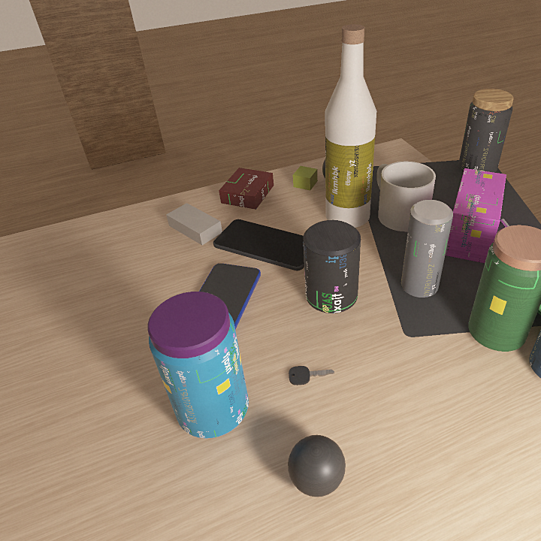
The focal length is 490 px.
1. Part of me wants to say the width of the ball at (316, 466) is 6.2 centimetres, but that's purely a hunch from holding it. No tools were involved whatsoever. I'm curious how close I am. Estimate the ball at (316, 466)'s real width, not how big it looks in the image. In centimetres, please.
5.4
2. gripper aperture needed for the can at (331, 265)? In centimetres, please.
7
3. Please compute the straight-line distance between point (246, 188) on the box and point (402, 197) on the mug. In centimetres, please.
27.9
